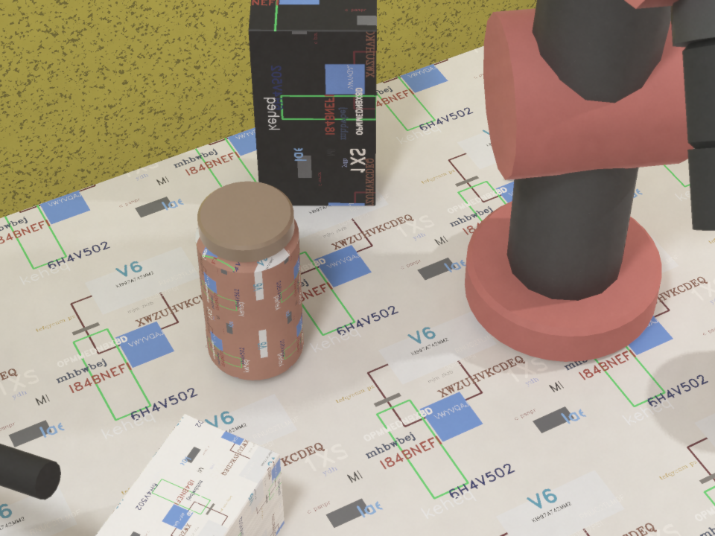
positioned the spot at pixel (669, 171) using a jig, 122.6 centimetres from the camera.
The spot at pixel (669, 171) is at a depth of 122.6 centimetres.
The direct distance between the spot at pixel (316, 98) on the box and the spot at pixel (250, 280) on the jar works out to 17.6 centimetres.
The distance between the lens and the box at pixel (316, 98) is 112.2 centimetres.
